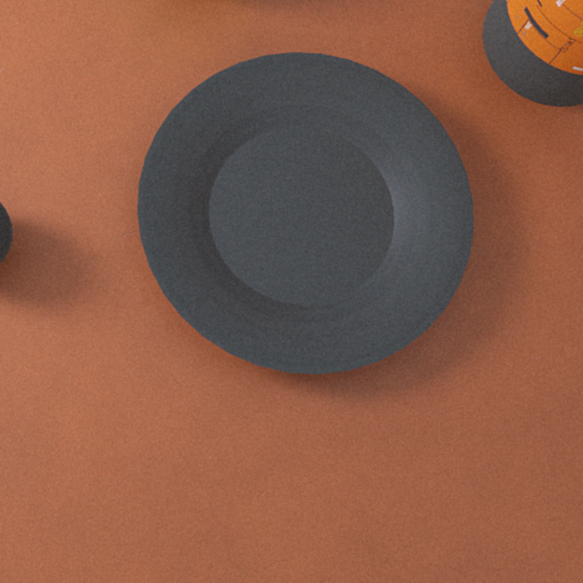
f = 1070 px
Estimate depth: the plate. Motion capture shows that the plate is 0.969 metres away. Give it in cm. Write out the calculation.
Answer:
Distance ~ 96.9 cm (given)
No estimate is needed, so the answer is 96.9 cm.
